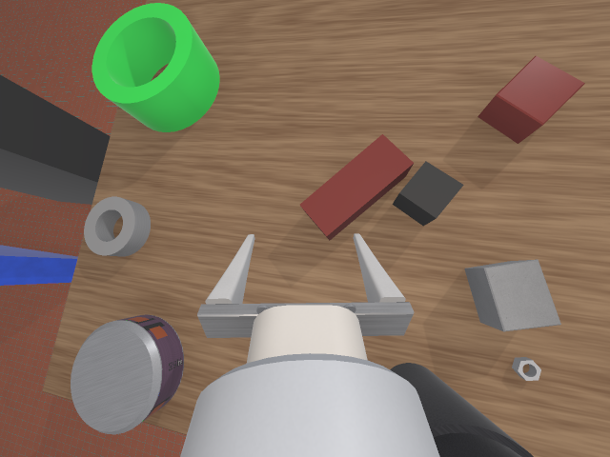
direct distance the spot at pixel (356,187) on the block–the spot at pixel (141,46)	27.8 cm
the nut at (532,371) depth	17 cm
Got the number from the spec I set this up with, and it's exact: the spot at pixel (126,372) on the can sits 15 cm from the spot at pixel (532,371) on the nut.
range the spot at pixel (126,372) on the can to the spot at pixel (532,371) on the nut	15 cm
